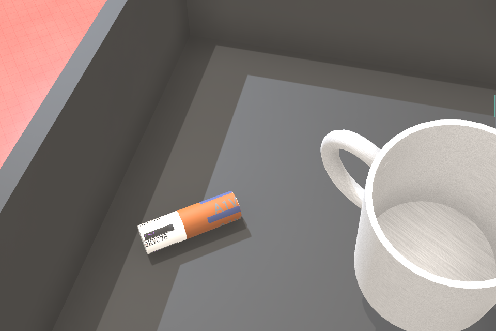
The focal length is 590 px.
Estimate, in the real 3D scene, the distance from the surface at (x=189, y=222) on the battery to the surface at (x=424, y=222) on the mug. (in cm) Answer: 15.4 cm.
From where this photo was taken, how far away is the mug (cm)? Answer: 34.6 cm.
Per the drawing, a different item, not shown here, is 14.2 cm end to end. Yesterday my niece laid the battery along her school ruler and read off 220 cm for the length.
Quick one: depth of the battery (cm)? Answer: 40.2 cm.
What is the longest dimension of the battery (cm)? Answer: I think there's been a mix-up: it looks like 7 cm, not 220 cm.
